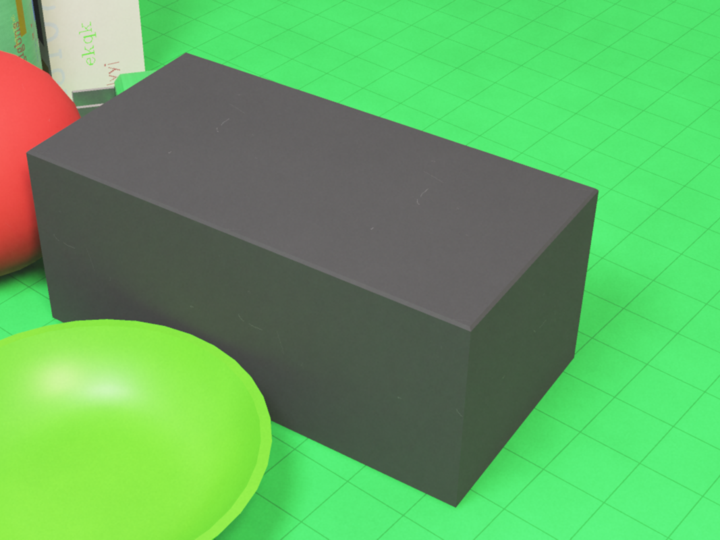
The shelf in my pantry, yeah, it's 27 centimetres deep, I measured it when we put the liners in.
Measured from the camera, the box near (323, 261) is 35.1 centimetres away.
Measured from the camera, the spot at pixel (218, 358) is 38.3 centimetres away.
